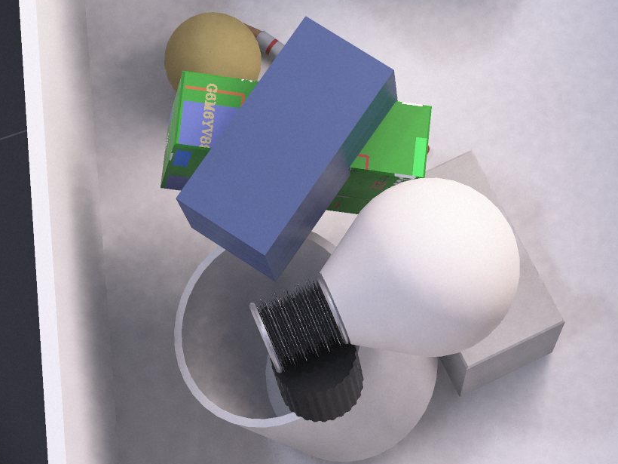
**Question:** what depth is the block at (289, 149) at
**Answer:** Depth: 63.4 cm.

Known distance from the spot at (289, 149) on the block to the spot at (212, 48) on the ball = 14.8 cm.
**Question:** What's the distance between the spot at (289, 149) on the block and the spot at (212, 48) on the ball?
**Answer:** 14.8 cm

